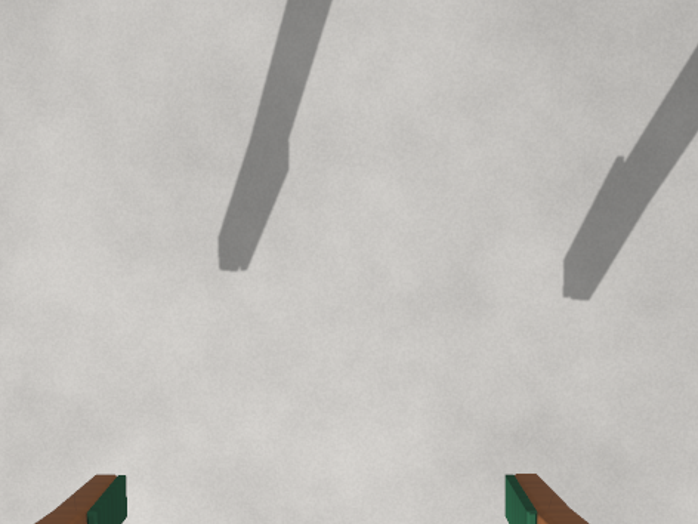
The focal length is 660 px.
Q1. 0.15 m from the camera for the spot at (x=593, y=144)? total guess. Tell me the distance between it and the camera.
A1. 0.167 m

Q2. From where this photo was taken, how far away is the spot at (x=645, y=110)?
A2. 0.166 m

